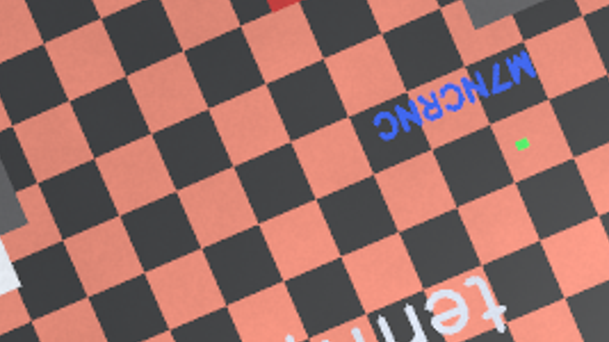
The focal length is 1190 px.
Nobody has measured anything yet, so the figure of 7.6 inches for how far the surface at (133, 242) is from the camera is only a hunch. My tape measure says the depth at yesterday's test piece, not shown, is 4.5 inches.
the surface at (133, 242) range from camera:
9.4 inches
